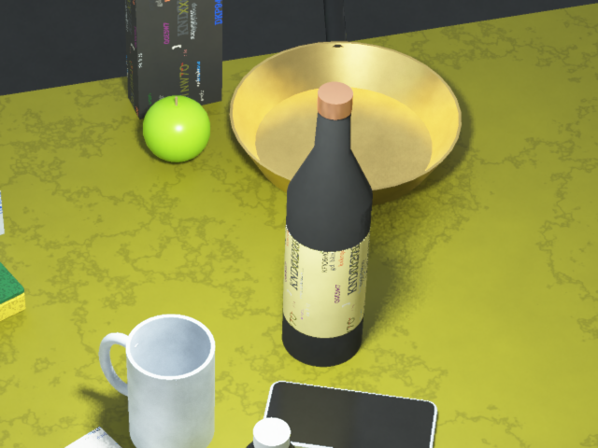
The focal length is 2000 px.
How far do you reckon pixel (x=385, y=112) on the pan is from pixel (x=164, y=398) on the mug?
approximately 53cm

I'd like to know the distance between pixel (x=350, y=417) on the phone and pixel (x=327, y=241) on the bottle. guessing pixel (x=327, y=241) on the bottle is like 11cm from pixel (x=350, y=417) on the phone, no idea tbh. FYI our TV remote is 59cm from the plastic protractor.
approximately 17cm

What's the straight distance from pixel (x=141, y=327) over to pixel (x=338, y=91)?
approximately 27cm

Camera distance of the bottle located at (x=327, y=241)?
approximately 176cm

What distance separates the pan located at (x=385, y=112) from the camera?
approximately 213cm

